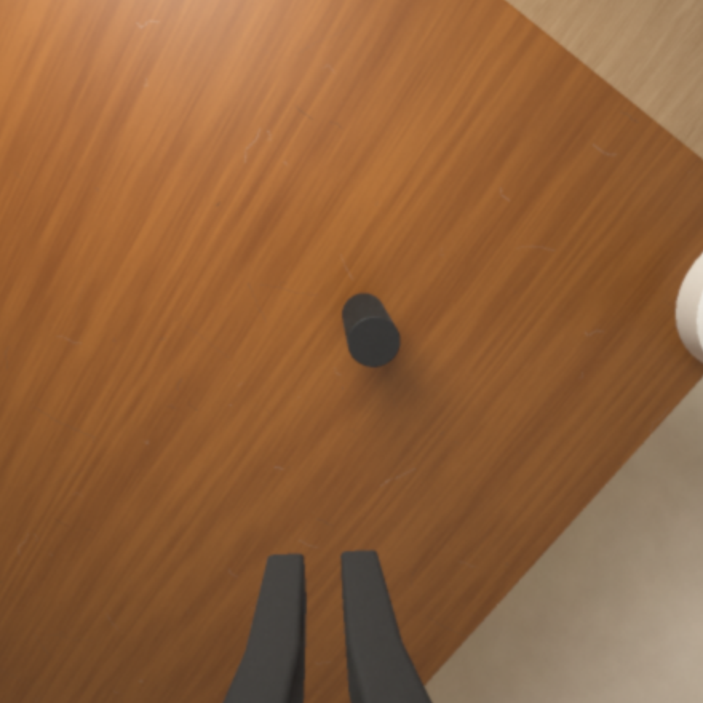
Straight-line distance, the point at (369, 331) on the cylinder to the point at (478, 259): 9 cm.
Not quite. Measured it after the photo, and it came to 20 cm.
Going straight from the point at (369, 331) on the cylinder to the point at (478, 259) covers 20 cm.
